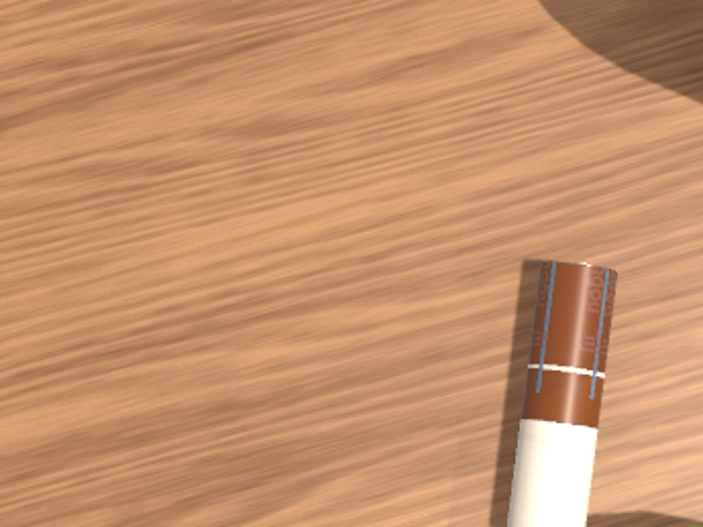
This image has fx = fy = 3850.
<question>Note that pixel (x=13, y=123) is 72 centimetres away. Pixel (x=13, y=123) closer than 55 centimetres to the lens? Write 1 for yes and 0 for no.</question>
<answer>0</answer>
